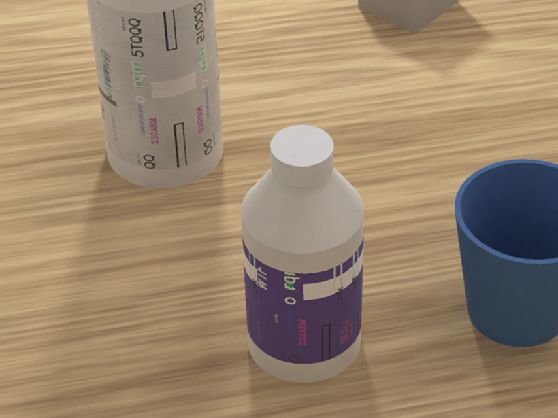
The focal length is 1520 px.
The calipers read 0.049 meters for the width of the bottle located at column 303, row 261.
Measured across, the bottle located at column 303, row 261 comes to 0.049 meters.
